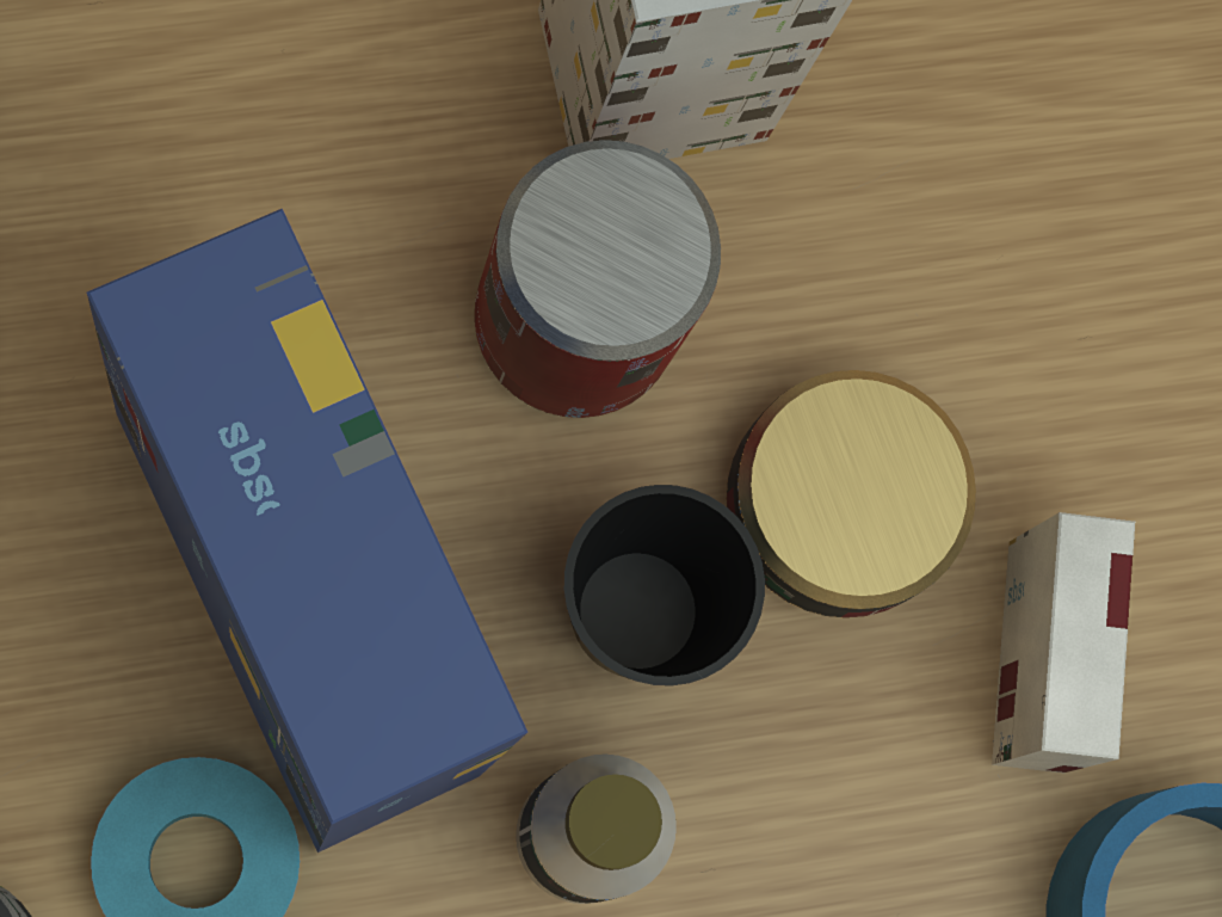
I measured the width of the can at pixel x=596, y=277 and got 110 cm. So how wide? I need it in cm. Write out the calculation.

110 cm can't be right, so I'll go by the picture.
Distance ≈ 97.6 cm
Endpoints: (500, 216), (684, 339)
Span in the image = √((684 - 500)² + (339 - 216)²) = 221 px
Focal length ≈ 2990 px
Actual span = distance × span in the image / focal length = 97.6 × 221 / 2990 = 7.2 cm
